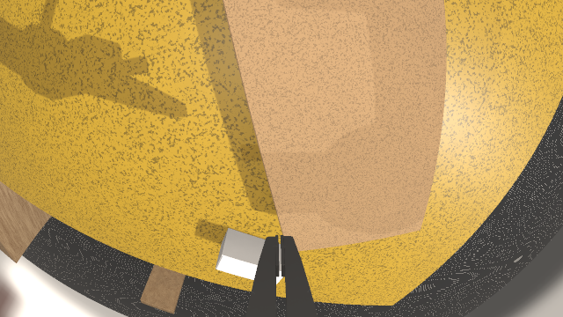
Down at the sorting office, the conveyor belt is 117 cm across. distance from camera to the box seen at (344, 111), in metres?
It's about 0.14 metres away.
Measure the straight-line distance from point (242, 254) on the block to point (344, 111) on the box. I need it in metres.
The distance is about 0.18 metres.
